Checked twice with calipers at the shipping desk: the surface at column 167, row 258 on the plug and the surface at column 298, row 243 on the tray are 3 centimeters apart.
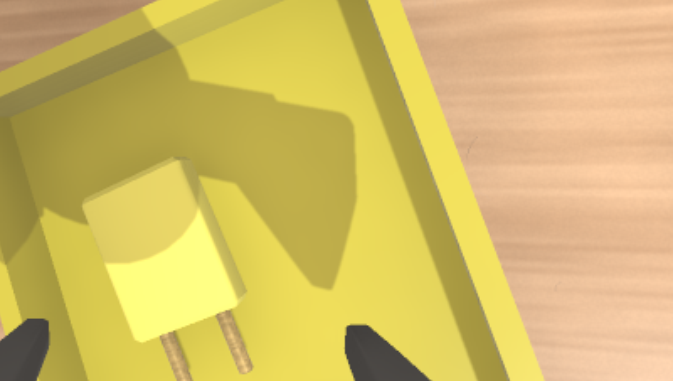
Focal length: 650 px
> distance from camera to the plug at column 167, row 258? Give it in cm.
That's 14.2 centimeters.
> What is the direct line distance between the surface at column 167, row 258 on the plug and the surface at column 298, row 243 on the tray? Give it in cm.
3 centimeters
